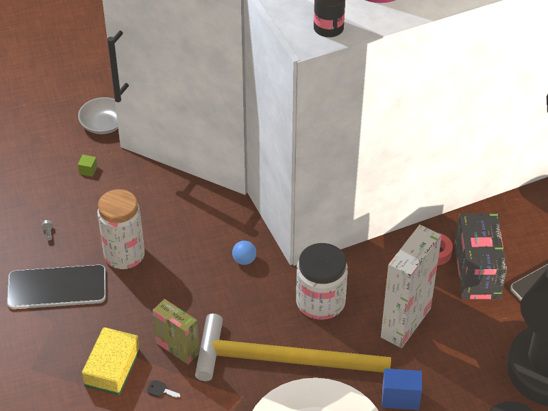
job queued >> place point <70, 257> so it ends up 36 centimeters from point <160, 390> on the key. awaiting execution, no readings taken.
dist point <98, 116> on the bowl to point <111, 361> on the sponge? 57 centimeters
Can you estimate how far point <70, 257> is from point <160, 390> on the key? 31 centimeters
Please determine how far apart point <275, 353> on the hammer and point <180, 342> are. 15 centimeters
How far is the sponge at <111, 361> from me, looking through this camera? 200 centimeters
